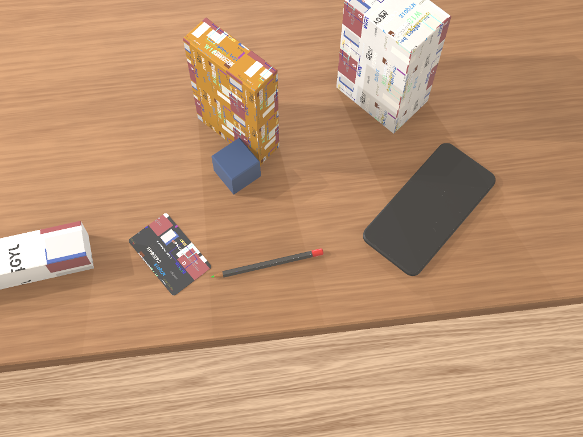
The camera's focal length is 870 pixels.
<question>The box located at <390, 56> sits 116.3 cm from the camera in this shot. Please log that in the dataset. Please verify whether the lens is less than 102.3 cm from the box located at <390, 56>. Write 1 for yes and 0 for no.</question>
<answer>0</answer>
